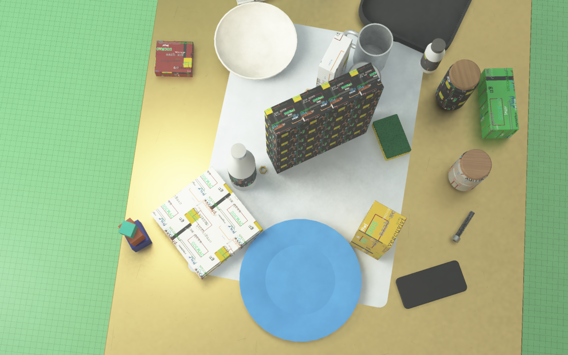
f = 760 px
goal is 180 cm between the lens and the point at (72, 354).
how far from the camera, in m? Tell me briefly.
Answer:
Somewhere near 2.28 meters.
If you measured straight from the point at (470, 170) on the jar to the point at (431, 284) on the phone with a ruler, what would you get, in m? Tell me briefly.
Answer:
Looks like 0.26 meters.
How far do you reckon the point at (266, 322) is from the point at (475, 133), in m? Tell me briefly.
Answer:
Looks like 0.63 meters.
